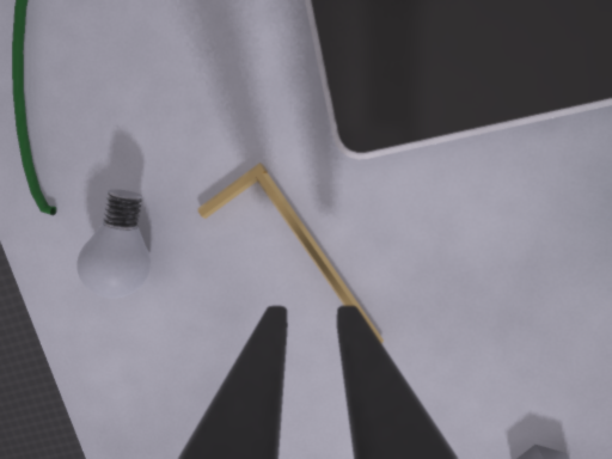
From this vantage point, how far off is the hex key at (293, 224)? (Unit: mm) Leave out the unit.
155
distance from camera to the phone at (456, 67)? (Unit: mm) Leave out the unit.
135
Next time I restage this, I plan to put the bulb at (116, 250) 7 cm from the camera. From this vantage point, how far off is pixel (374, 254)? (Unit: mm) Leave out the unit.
157
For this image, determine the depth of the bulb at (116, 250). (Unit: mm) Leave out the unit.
148
